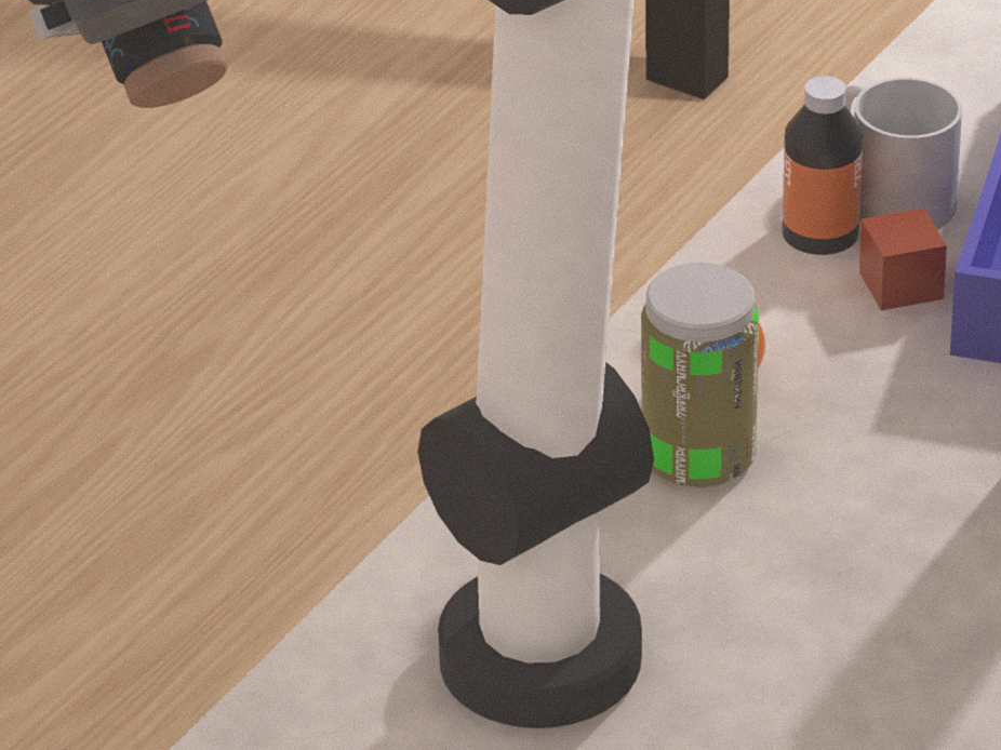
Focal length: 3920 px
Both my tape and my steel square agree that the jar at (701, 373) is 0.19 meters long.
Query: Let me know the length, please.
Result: 0.19 meters
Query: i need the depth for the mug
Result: 3.53 meters
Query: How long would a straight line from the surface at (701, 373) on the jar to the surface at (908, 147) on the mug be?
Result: 0.41 meters
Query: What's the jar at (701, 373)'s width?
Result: 0.1 meters
